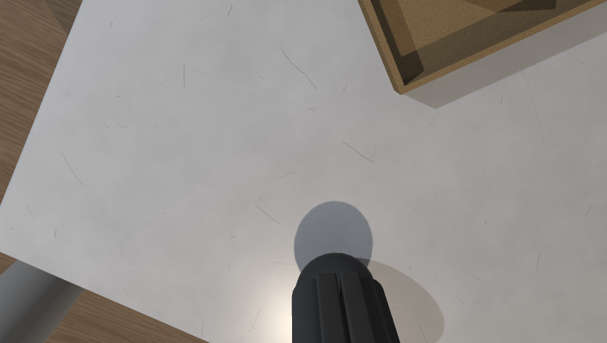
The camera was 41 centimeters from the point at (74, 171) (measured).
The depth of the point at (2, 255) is 134.9 centimeters.
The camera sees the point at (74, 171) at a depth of 41 centimeters.
